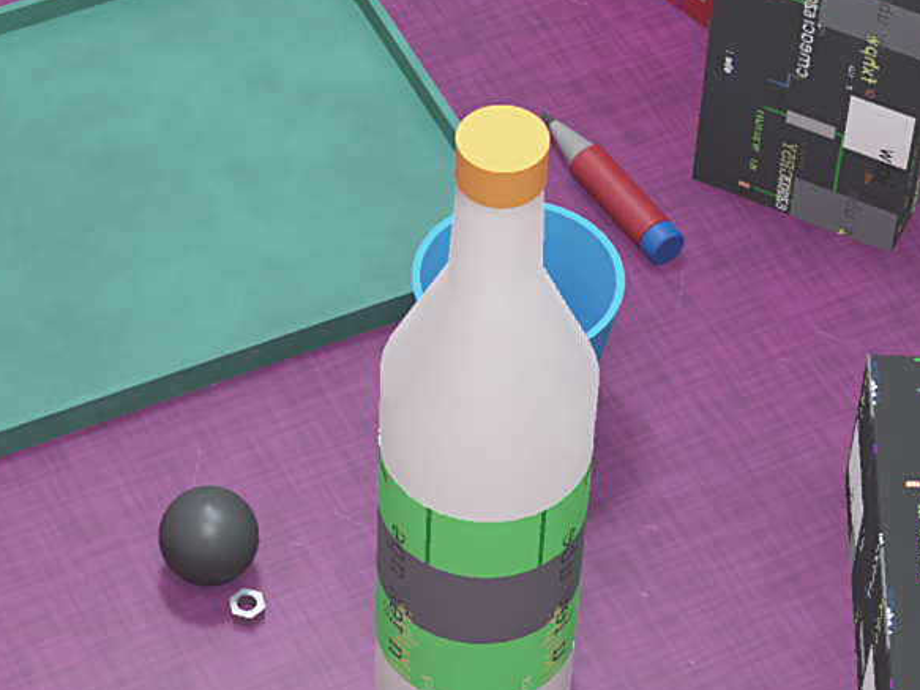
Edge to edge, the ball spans 0.04 meters.
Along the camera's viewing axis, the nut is 1.39 meters out.
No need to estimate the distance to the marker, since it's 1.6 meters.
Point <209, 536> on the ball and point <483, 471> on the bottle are 0.2 meters apart.
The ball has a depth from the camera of 1.45 meters.
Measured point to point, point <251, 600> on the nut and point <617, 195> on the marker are 0.27 meters apart.
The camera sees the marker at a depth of 1.6 meters.
